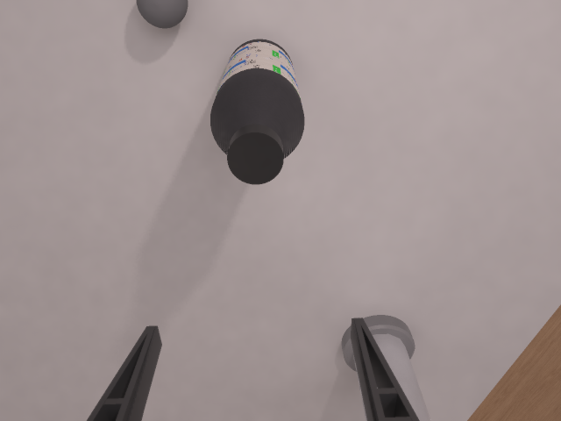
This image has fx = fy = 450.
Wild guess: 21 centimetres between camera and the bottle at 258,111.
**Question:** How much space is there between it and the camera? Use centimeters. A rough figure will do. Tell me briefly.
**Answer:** Close to 25 centimetres.

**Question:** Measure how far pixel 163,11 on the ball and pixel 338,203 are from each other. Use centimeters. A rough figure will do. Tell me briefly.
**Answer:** roughly 25 centimetres

